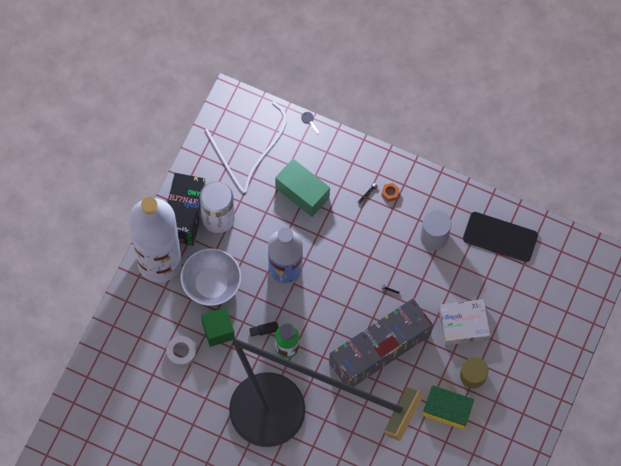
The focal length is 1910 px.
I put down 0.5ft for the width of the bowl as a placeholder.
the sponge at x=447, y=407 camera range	12ft
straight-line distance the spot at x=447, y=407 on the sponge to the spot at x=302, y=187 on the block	1.7ft
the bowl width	0.4ft
